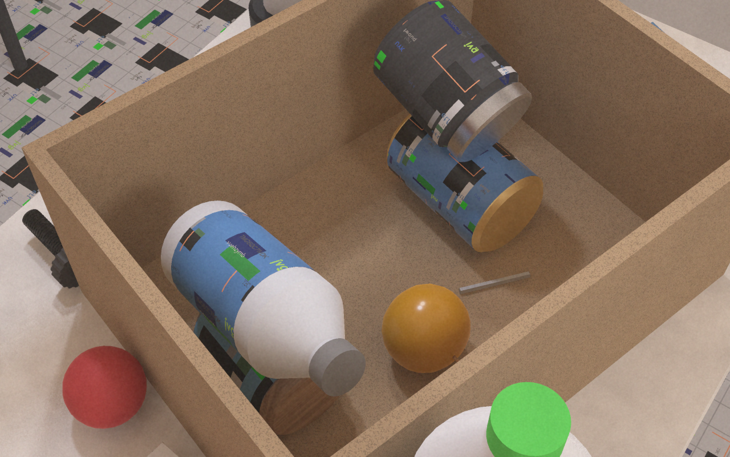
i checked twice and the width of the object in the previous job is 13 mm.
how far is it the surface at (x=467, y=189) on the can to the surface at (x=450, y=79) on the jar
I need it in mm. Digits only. 91
